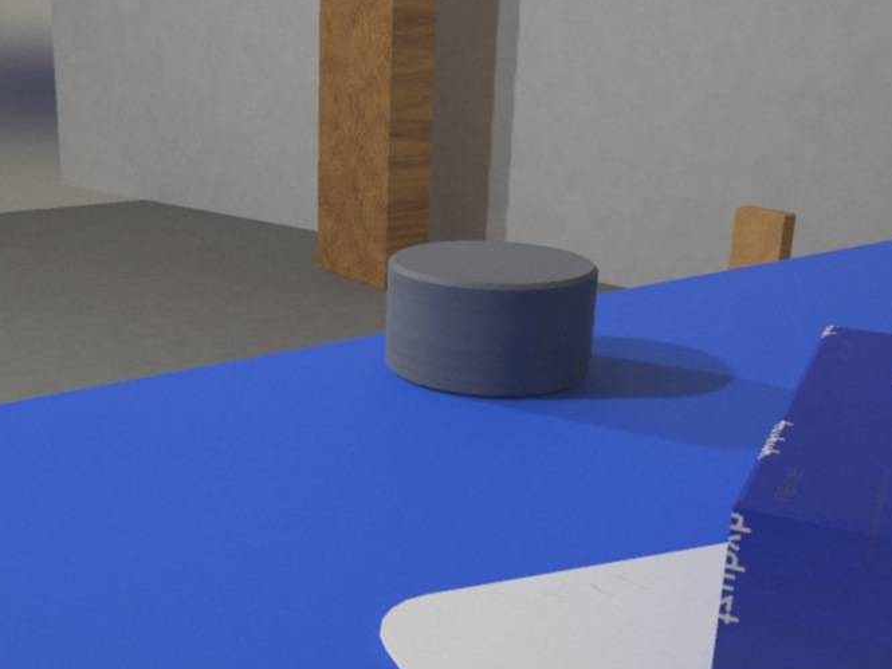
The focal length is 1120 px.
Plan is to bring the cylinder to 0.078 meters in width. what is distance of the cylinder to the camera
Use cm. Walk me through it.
Physical size ≈ 4.4 cm
Edges: (387, 314), (593, 324)
Size in the image = √((593 − 387)² + (324 − 314)²) = 206 px
Depth = focal length × physical size / size in the image = 1120 × 4.4 / 206 = 23.9 cm
